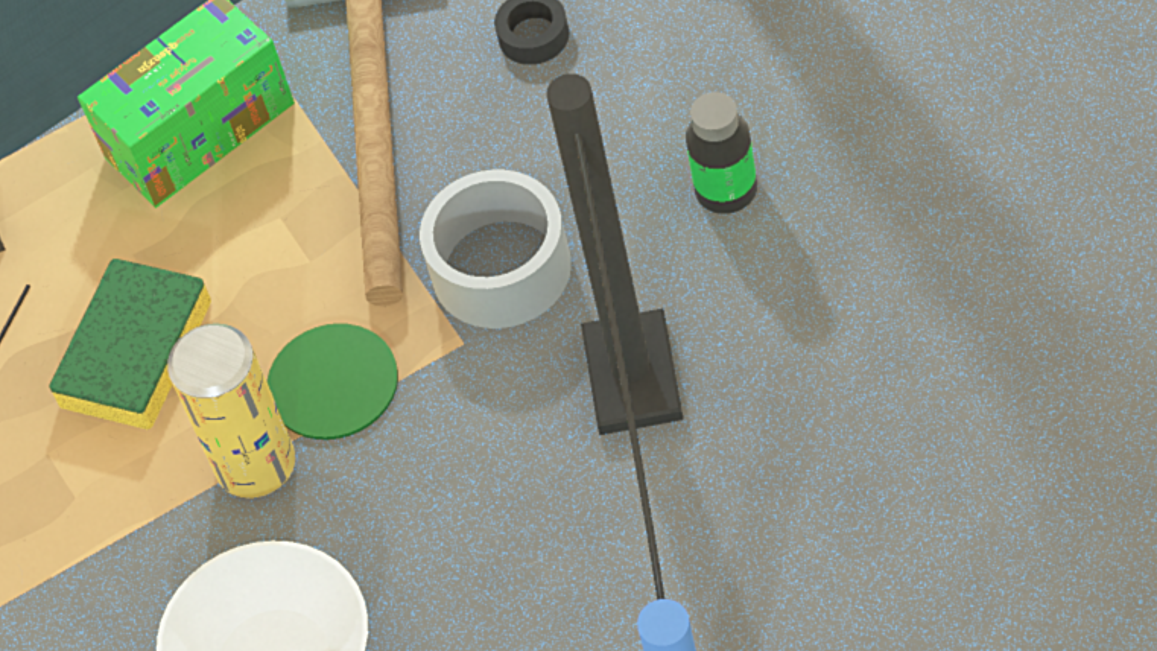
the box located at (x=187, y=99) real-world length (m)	0.14
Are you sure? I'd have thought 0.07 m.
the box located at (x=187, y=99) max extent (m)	0.14
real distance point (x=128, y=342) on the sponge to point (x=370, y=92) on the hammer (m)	0.25
